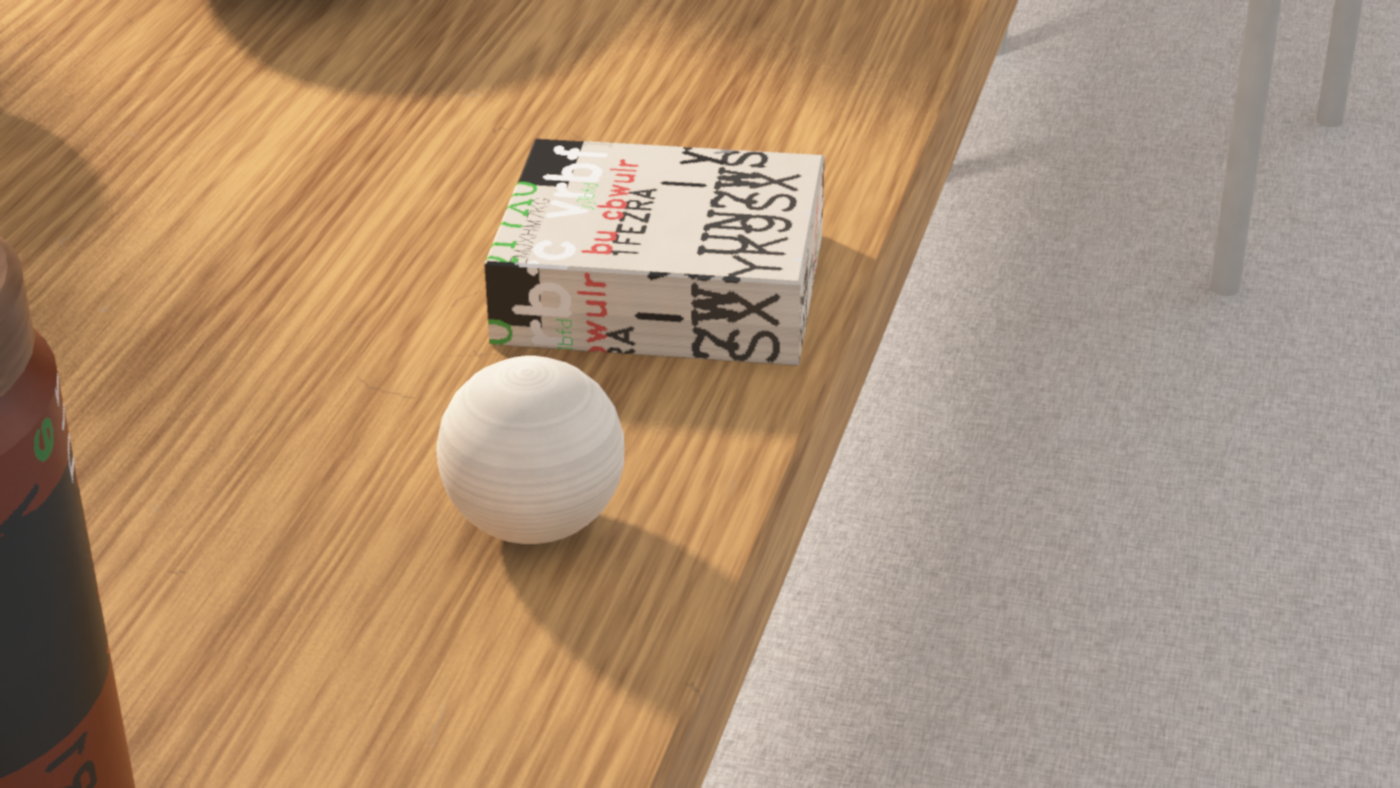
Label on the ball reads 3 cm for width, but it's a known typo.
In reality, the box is 8 cm wide.
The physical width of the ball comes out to 4 cm.
